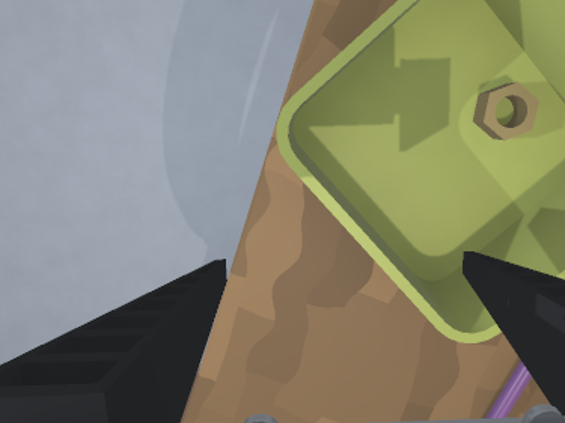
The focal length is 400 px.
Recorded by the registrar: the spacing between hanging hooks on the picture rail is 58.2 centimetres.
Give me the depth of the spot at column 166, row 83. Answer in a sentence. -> The spot at column 166, row 83 sits about 92.6 centimetres away.
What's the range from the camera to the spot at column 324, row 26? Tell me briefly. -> Depth: 19.8 centimetres.
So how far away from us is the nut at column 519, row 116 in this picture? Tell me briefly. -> 19.3 centimetres, roughly.
